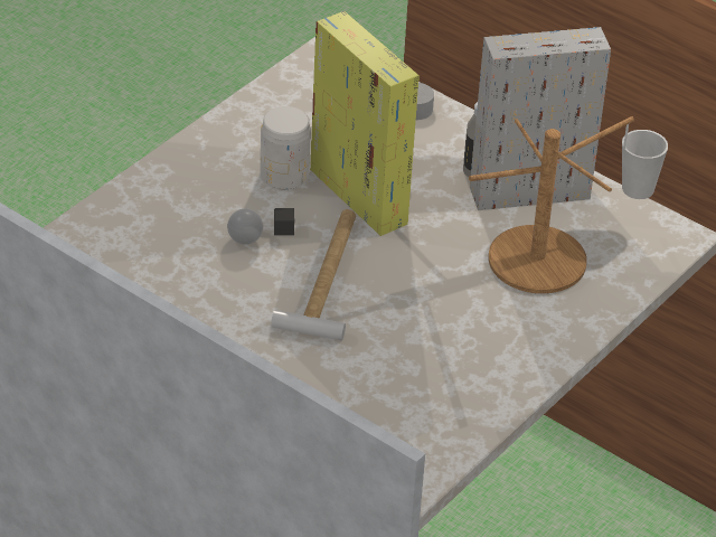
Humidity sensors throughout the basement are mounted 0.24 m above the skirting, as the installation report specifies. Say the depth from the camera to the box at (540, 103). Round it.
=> 3.8 m
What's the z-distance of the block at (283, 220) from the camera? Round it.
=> 3.9 m
